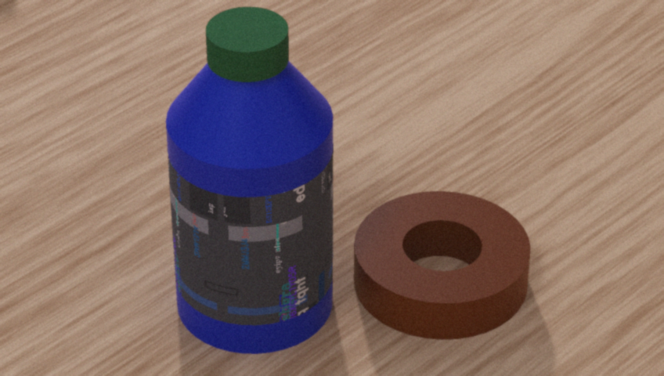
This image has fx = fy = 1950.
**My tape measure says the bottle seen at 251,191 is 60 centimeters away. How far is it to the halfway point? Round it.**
30 centimeters

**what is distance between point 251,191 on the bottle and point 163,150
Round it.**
around 14 centimeters

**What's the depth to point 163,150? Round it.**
around 73 centimeters

